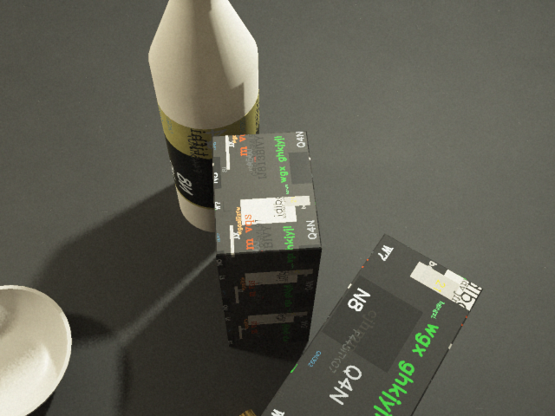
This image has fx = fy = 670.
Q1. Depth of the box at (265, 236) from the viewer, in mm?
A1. 414 mm

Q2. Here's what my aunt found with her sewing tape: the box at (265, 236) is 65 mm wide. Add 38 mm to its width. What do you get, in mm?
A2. 103 mm

